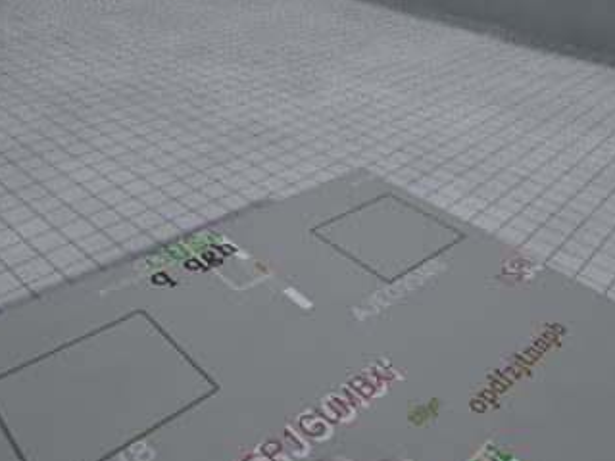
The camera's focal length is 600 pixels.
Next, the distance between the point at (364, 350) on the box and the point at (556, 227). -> 15.6 cm.
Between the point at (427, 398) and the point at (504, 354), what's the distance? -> 2.9 cm.
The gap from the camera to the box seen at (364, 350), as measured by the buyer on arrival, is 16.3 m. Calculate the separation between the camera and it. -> Roughly 16.3 cm. The 16.3 m figure must have the wrong number or unit.
